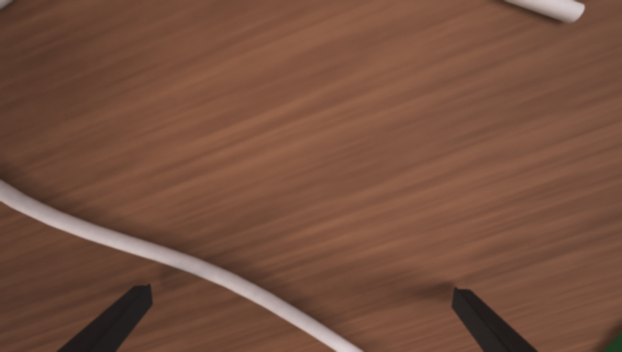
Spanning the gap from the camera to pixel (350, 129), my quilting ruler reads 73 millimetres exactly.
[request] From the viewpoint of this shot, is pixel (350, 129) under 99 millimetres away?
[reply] Yes
